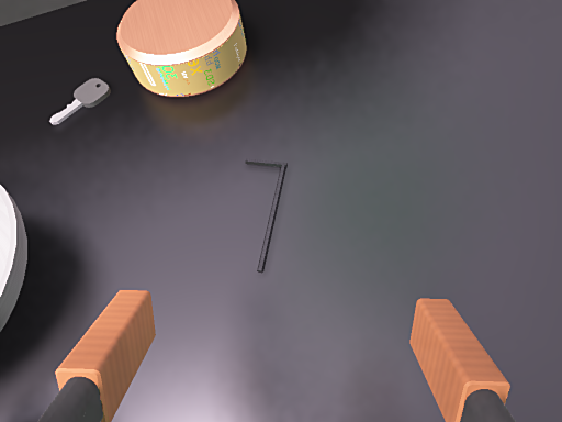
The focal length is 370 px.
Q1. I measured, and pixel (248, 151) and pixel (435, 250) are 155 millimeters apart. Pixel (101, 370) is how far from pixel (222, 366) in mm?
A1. 129 millimeters

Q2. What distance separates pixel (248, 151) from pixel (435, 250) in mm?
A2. 155 millimeters, as you mentioned.

